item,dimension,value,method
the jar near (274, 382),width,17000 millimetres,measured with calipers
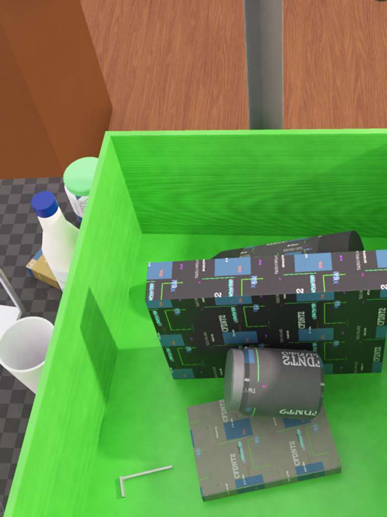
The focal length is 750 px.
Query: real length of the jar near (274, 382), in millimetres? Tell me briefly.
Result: 124 millimetres.
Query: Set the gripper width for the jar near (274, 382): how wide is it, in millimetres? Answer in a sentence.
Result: I think there's been a mix-up: it looks like 81 millimetres, not 17000 millimetres.
